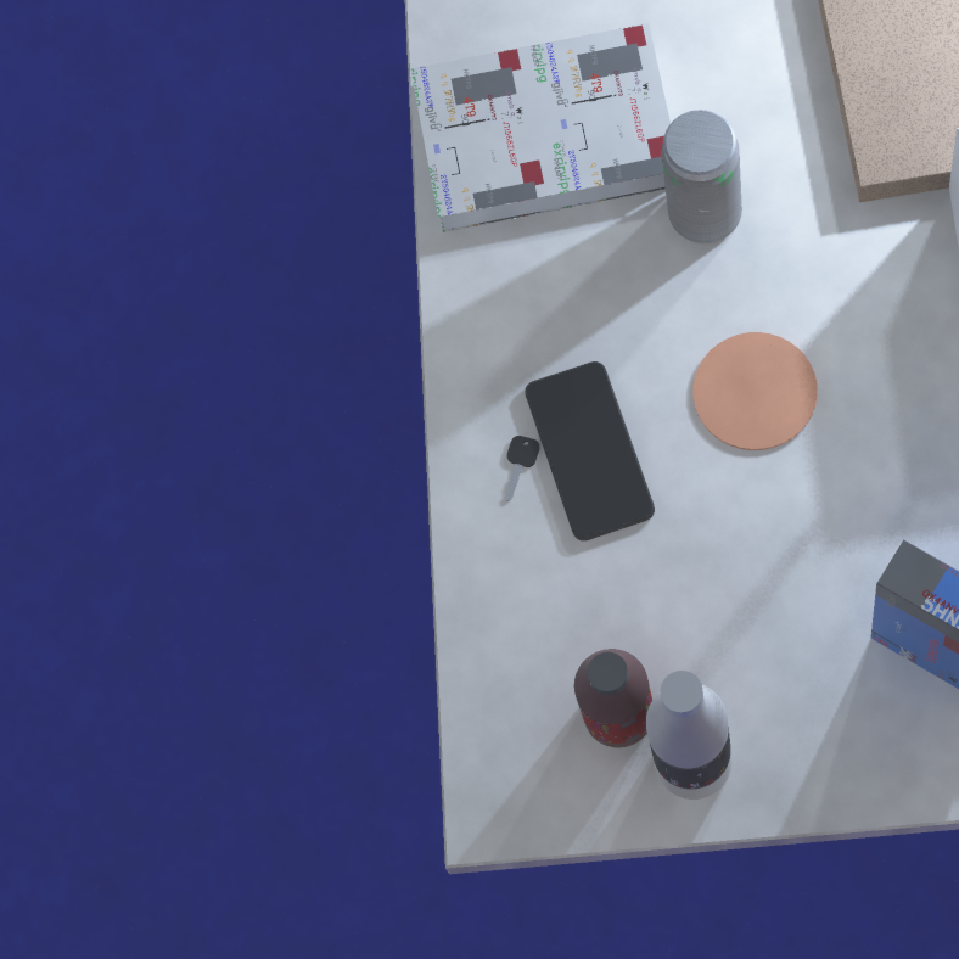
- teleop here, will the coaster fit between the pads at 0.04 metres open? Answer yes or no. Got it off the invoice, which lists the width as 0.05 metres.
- no
